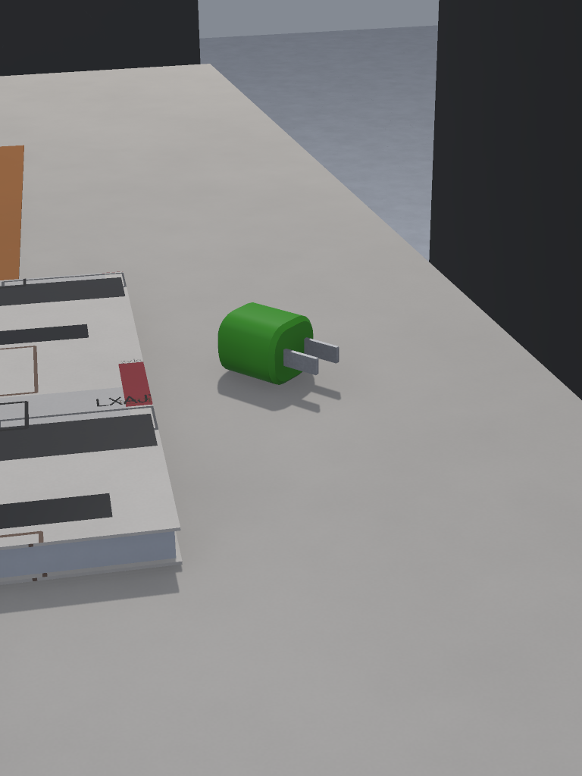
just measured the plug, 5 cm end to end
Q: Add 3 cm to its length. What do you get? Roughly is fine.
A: 8 cm
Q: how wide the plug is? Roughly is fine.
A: 3 cm
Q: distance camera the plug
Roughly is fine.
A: 50 cm
